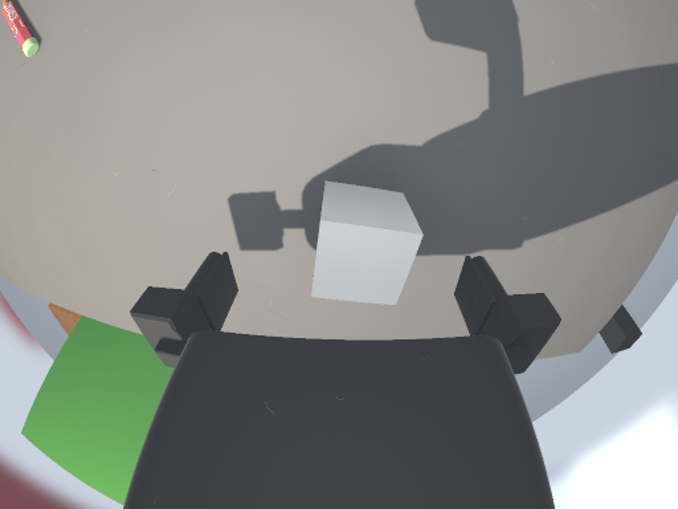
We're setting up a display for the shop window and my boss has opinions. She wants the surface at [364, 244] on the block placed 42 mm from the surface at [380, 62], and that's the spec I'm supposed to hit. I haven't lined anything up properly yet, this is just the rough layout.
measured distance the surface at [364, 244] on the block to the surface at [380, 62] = 73 mm
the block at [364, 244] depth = 95 mm
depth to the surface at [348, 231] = 92 mm
